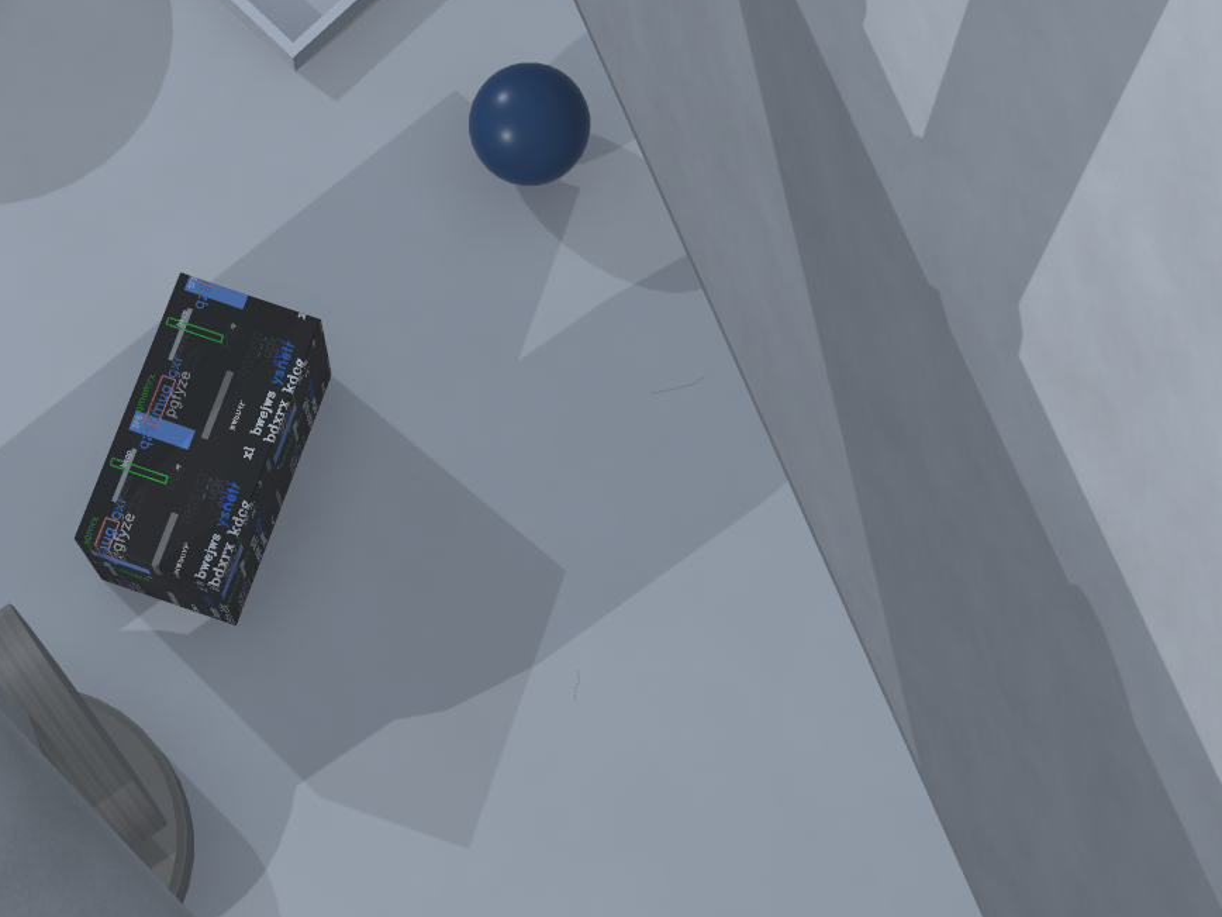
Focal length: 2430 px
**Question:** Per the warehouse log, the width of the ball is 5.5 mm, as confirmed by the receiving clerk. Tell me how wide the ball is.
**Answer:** That 5.5 mm doesn't fit this picture. I'd estimate 5.5 cm.

